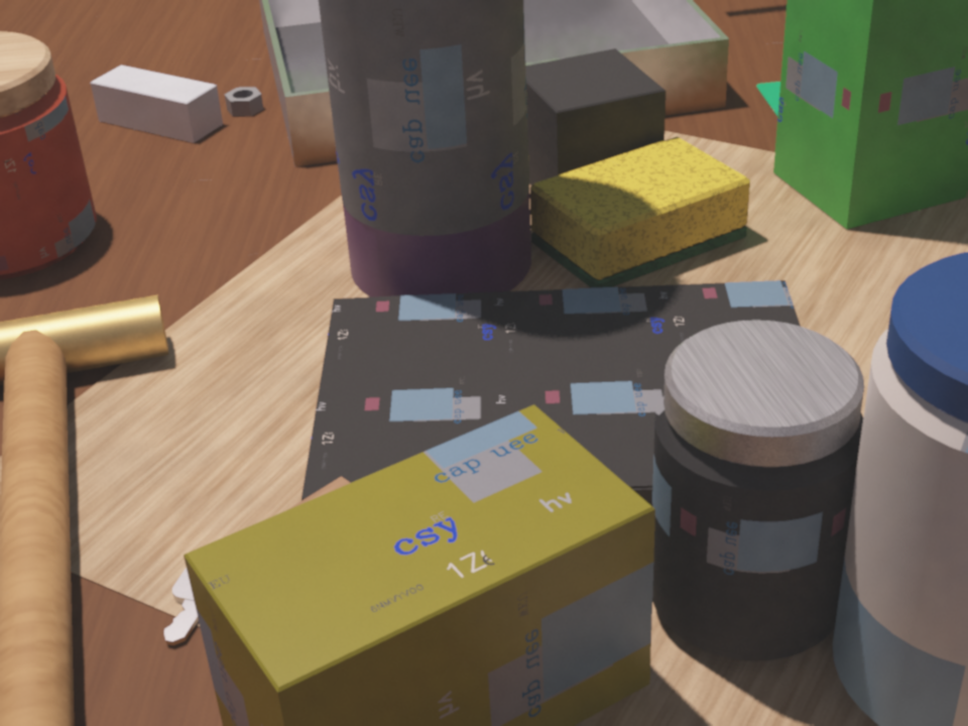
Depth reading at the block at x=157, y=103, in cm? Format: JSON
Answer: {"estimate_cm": 79.7}
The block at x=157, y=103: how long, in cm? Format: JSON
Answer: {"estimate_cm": 7.8}
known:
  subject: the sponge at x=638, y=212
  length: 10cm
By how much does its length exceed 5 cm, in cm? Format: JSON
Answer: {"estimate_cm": 5}
